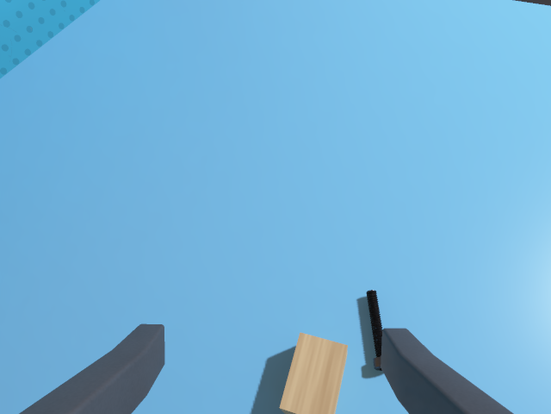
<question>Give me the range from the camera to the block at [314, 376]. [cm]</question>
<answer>19.4</answer>
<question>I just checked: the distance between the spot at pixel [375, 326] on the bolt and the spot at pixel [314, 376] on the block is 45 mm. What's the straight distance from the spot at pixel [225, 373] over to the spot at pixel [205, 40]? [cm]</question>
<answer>31.6</answer>
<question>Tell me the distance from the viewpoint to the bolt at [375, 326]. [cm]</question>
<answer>21.6</answer>
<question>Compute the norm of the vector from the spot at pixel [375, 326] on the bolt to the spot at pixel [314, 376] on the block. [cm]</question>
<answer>4.5</answer>
